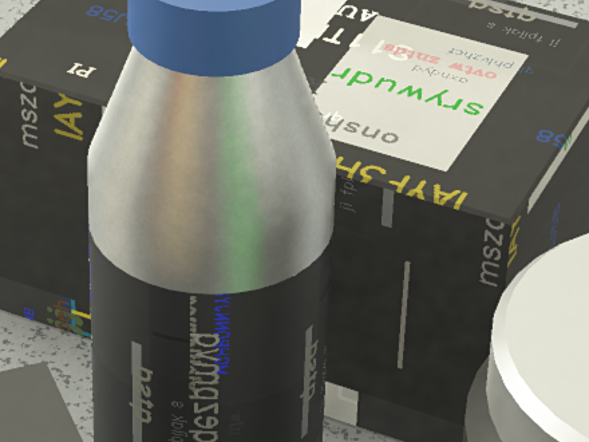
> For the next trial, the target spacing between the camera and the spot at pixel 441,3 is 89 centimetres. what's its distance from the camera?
52.7 centimetres
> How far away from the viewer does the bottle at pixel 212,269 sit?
41.7 centimetres
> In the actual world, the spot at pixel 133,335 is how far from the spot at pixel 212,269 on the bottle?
2.4 centimetres
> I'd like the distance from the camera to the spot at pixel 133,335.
43.1 centimetres
